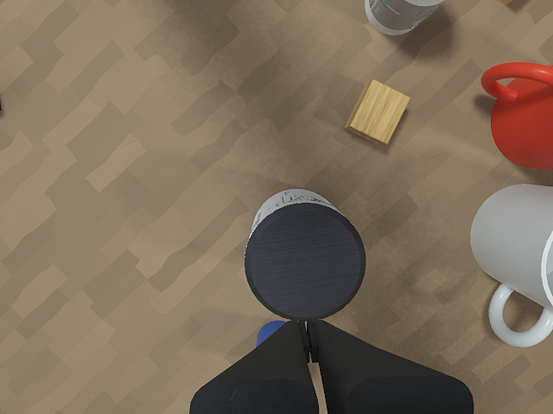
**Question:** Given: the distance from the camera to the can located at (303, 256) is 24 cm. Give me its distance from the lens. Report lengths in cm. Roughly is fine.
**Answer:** 24

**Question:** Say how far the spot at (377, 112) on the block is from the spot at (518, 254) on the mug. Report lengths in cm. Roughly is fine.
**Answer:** 13

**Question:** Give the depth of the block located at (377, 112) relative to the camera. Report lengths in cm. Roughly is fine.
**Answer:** 30

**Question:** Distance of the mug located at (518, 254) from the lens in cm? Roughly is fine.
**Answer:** 27

